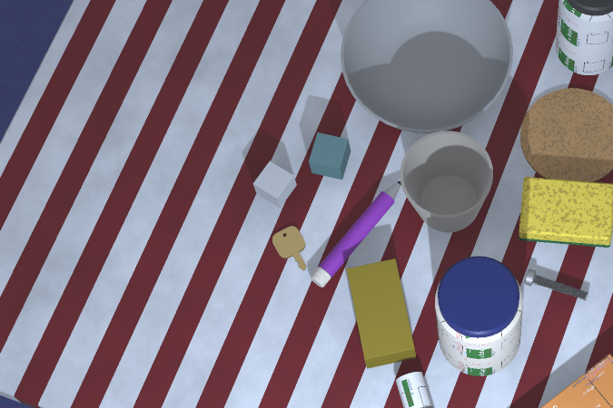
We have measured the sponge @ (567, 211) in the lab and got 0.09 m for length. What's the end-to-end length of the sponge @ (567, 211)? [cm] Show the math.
Physical size: about 9.0 cm (given)
No estimate is needed, so the answer is 9.0 cm.
